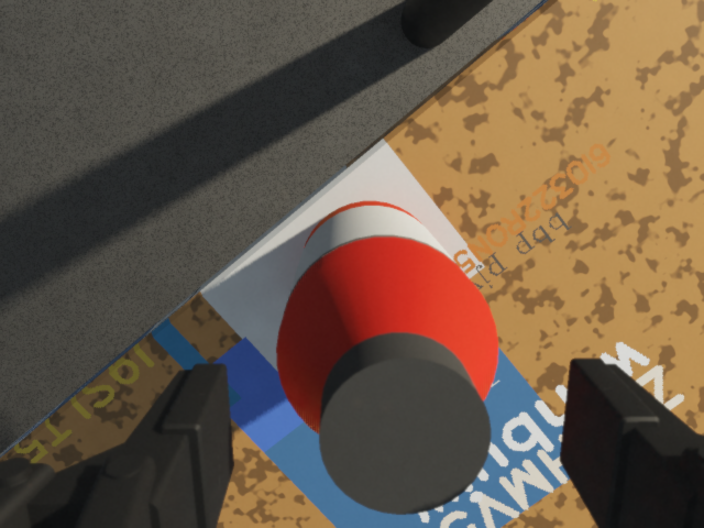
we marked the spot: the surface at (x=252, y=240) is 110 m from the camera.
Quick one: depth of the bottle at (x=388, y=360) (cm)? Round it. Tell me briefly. About 10 cm from the camera.
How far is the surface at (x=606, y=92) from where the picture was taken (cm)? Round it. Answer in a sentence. The surface at (x=606, y=92) sits about 21 cm away.
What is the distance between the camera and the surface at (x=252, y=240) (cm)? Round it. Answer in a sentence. It looks closer to 107 cm, so I'd double-check that 110 m.
